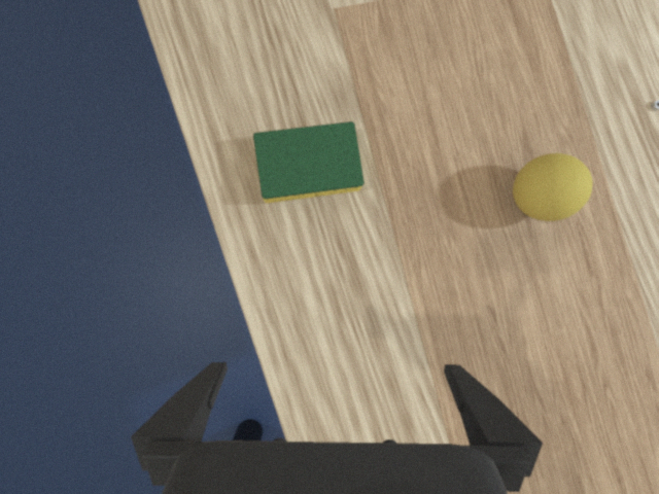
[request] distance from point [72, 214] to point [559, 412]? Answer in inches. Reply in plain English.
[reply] About 56.3 in apart.
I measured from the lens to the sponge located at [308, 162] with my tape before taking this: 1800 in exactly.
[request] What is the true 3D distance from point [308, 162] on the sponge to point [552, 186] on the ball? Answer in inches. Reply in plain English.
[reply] Roughly 8.9 in.
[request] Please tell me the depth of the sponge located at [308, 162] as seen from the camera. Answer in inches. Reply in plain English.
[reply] I think there's been a mix-up: it looks like 13.4 in, not 1800 in.
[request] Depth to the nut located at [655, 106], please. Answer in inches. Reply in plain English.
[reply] Maybe 15.6 in.
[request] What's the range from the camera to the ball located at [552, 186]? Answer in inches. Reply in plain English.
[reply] Close to 12.6 in.
